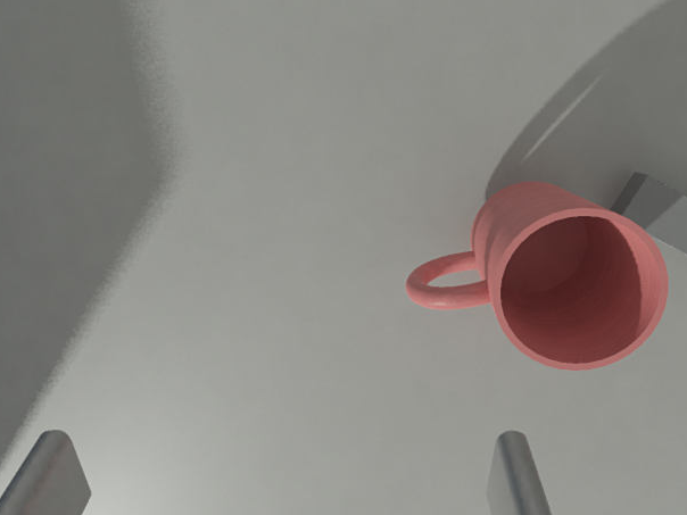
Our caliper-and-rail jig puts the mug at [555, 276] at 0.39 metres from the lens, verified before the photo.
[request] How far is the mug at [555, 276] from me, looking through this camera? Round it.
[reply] 0.39 metres
